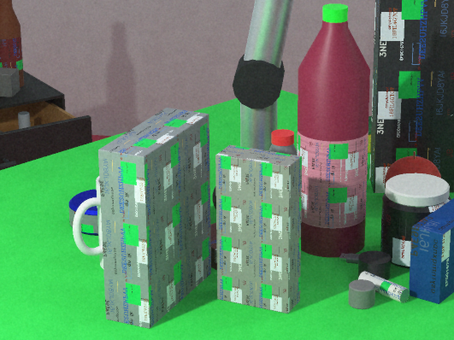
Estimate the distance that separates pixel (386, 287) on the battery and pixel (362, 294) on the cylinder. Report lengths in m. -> It comes to 0.04 metres.
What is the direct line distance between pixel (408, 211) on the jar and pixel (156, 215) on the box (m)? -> The distance is about 0.33 metres.
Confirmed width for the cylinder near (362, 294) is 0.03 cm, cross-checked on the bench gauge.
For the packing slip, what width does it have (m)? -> I think there's been a mix-up: it looks like 0.03 metres, not 0.03 cm.
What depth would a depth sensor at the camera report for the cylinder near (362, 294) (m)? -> 1.56 metres from the camera.
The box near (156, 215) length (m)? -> Around 0.24 metres, longest side.
